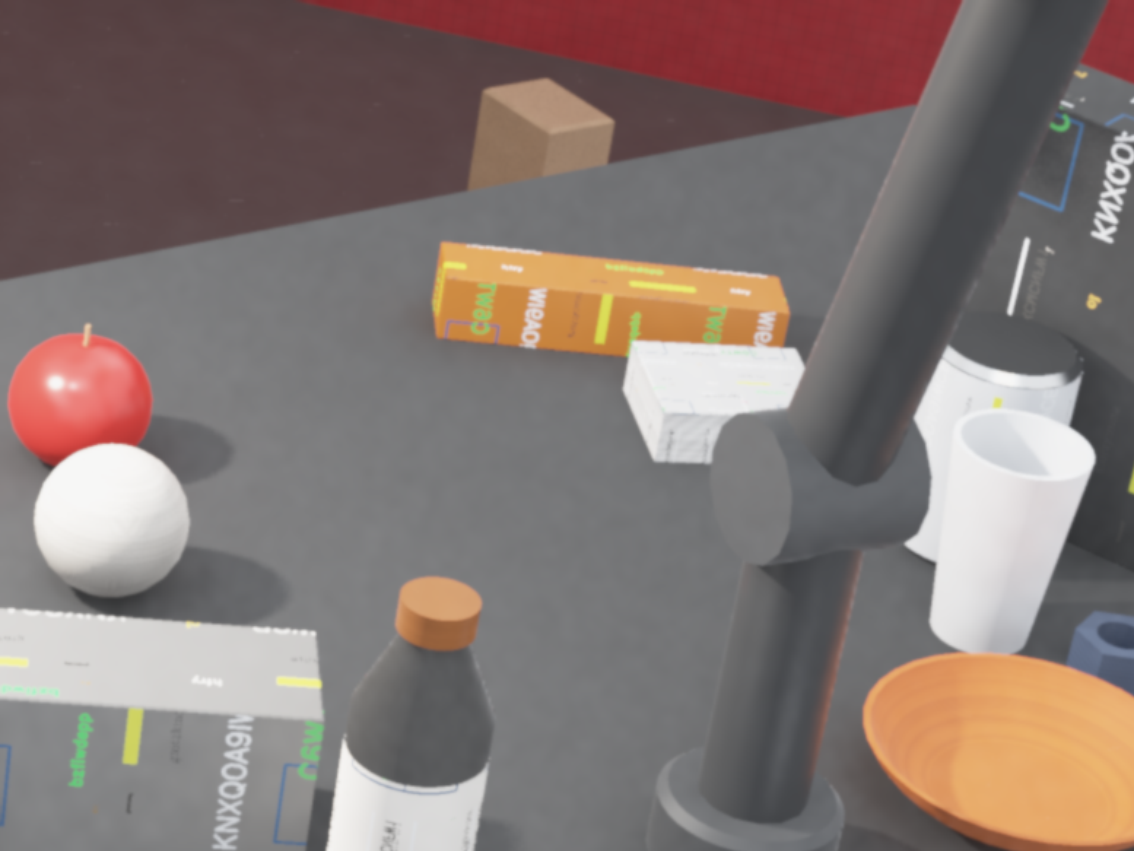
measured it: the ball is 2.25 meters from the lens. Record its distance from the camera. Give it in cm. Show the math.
Distance from the camera = 225.0 cm, as given
So the depth is 225.0 cm.
